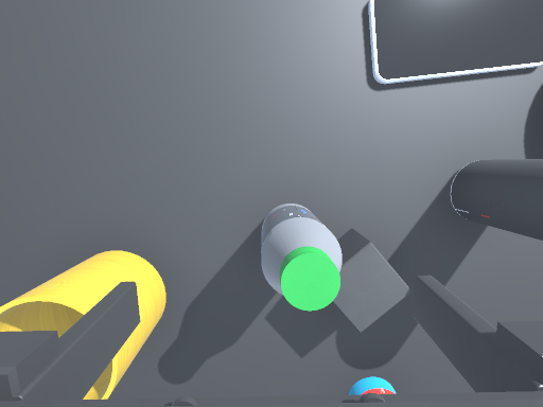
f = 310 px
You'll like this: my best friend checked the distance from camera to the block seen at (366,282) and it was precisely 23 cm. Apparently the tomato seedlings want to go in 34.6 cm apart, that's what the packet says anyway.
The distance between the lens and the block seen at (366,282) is 23 cm.
